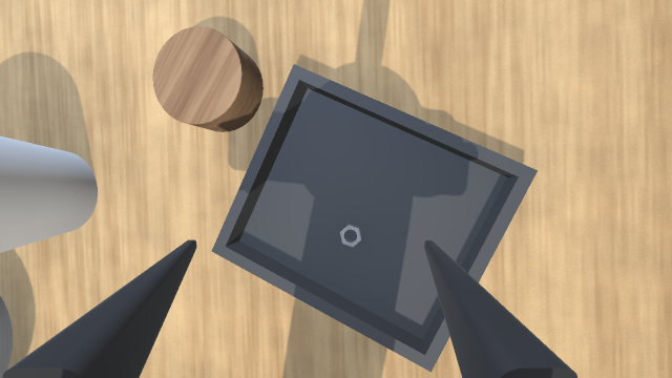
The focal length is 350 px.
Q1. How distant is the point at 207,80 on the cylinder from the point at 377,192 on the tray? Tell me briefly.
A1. Approximately 12.8 centimeters.

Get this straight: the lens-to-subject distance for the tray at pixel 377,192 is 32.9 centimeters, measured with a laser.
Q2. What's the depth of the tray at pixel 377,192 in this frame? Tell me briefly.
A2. It's 32.9 centimeters.

